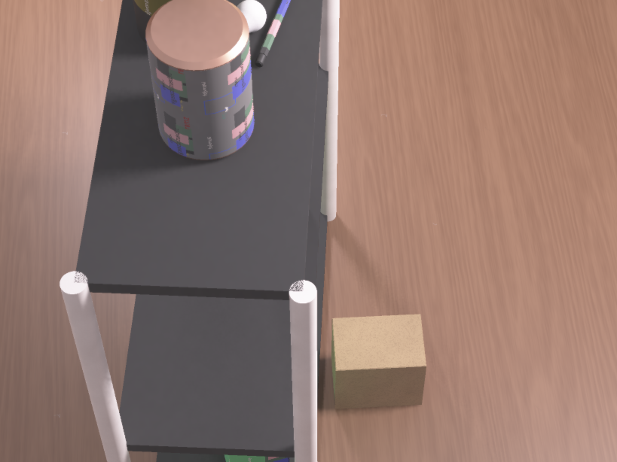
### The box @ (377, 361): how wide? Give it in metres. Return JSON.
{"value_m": 0.097}

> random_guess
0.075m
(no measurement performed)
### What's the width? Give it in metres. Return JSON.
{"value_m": 0.097}

